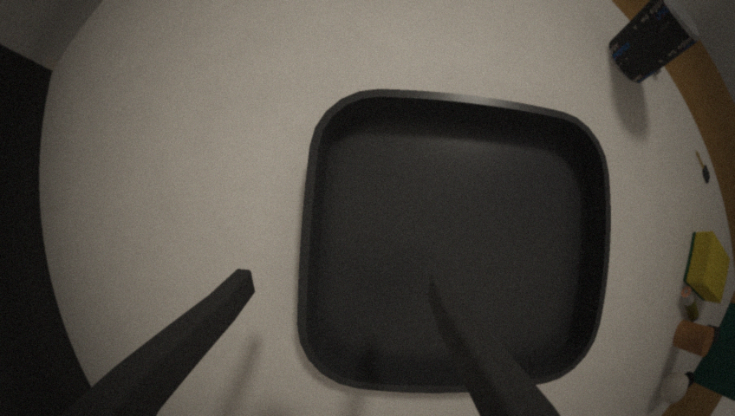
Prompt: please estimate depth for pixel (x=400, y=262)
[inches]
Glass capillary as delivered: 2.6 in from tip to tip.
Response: 7.9 in

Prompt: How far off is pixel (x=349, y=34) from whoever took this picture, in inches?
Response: 8.9 in

